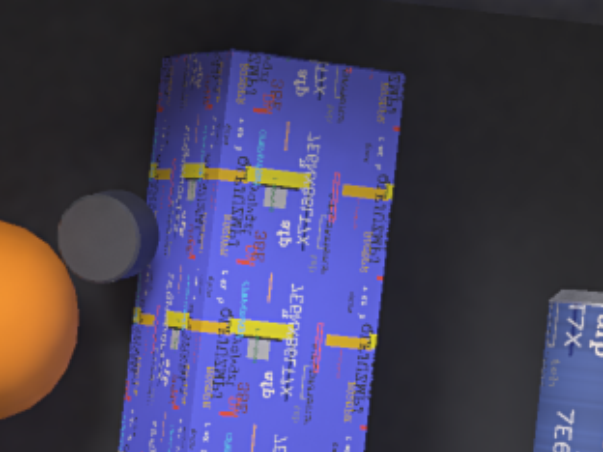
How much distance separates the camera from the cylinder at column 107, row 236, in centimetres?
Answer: 121.2 cm
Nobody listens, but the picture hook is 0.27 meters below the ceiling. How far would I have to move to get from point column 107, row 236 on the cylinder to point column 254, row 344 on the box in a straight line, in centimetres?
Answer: 7 cm
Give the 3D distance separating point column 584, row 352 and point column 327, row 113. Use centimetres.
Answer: 12.6 cm
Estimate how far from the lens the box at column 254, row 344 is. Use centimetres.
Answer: 118.2 cm
